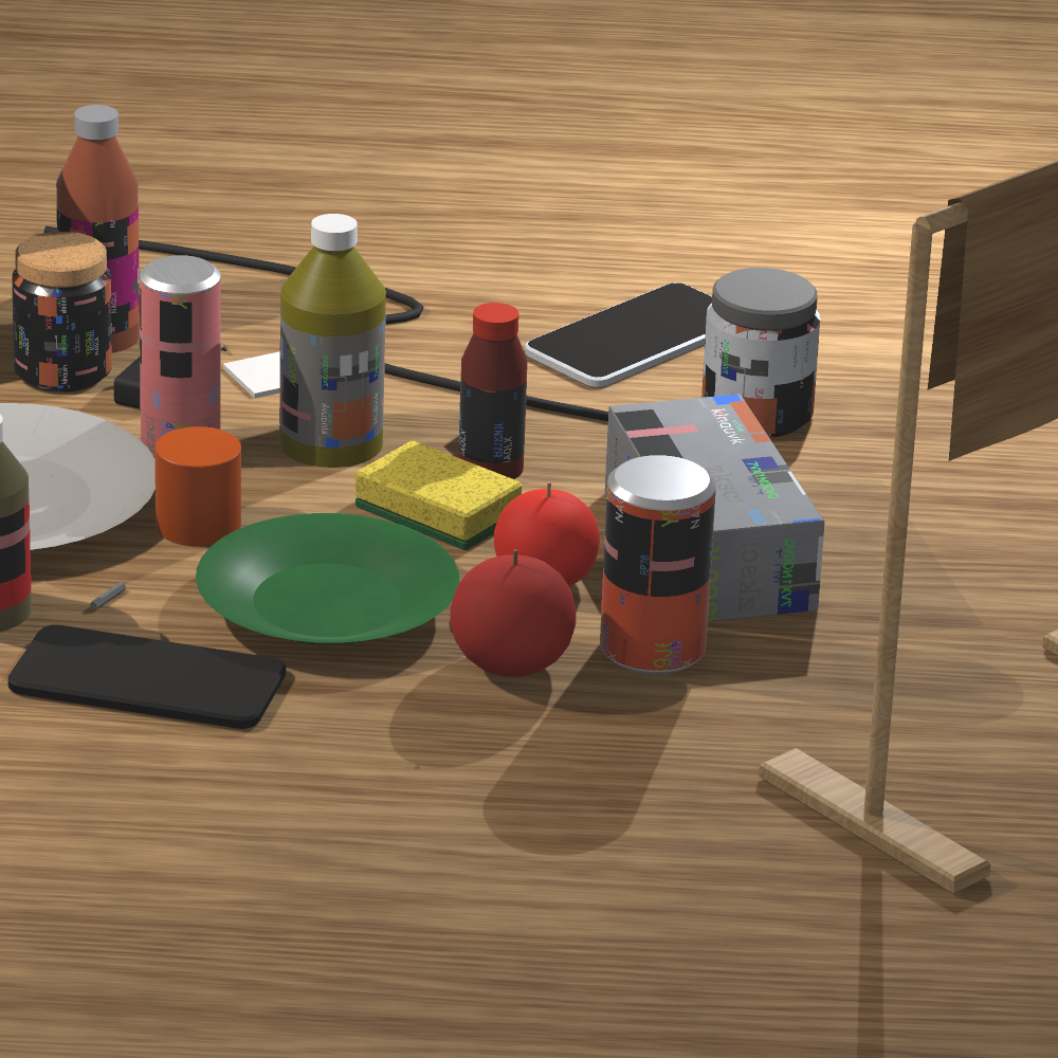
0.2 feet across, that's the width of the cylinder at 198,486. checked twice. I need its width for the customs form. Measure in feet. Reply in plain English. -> You said it's 0.2 feet.
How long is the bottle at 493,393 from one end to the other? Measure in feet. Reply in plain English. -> 0.4 feet end to end.
